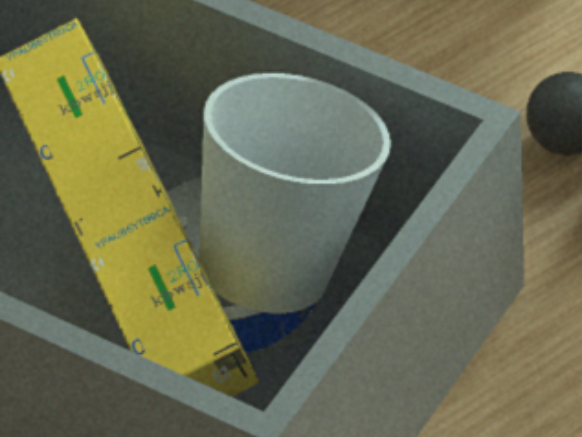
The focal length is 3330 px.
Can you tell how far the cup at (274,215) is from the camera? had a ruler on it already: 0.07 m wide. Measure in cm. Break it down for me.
Actual size = 7.0 cm (given)
Edge pixels: (203, 189), (368, 196)
Size in the image = sqrt((368 - 203)**2 + (196 - 189)**2) = 165 px
Distance from the camera = focal length * actual size / size in the image = 3330 * 7.0 / 165 = 141.3 cm
